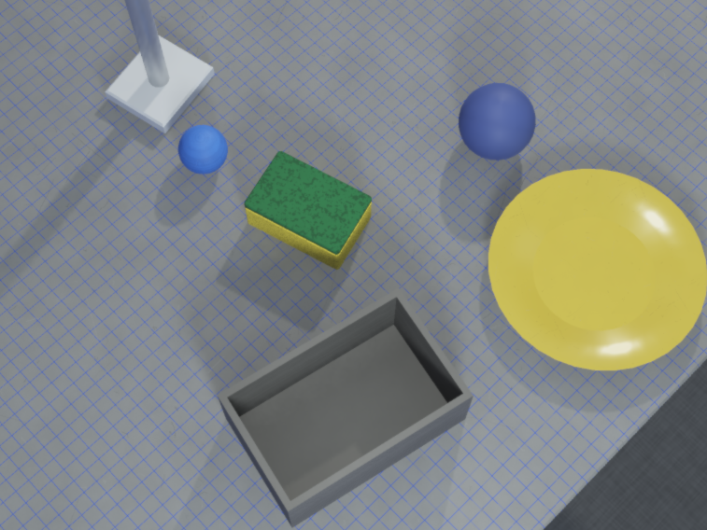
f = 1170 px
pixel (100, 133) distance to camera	1.04 metres.
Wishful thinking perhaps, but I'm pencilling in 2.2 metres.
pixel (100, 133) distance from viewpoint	1.04 metres.
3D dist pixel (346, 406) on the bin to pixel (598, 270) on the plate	0.24 metres.
